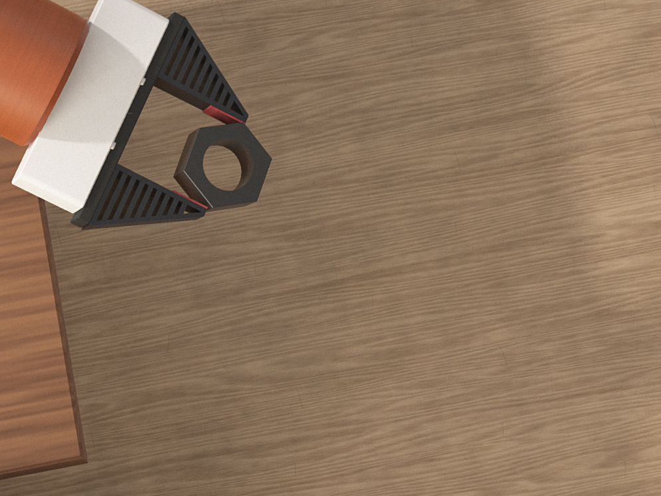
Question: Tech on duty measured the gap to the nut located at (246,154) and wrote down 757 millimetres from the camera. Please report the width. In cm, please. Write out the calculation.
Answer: Depth ~ 75.7 cm (given)
Edges: (187, 195), (257, 140)
Span in pixels = sqrt((257 - 187)**2 + (195 - 140)**2) = 89 px
Focal length ~ 1590 px
True span = depth * span in pixels / focal length = 75.7 * 89 / 1590 = 4.2 cm
